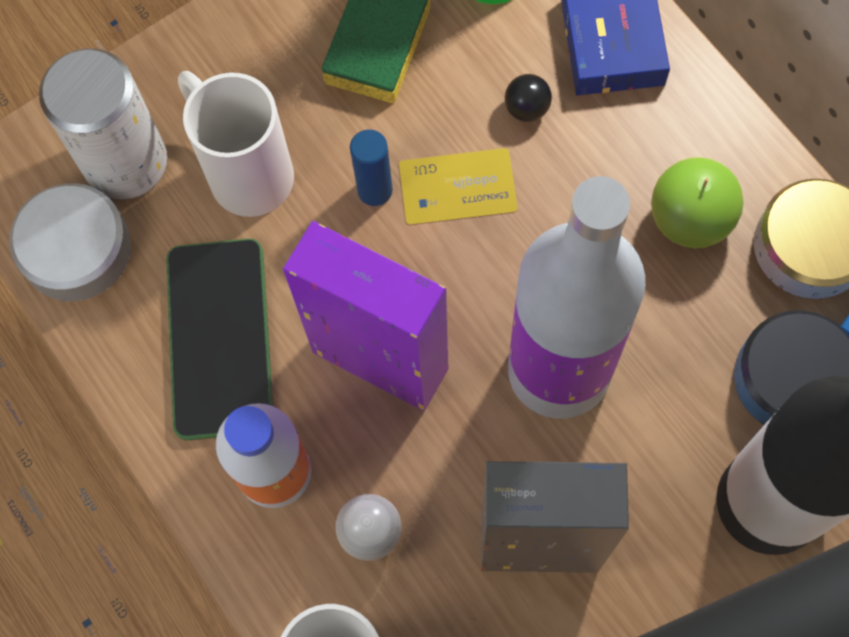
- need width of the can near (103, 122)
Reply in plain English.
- Somewhere near 6.3 centimeters.
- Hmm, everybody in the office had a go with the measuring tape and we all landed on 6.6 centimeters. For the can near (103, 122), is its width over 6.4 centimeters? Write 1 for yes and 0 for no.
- 1
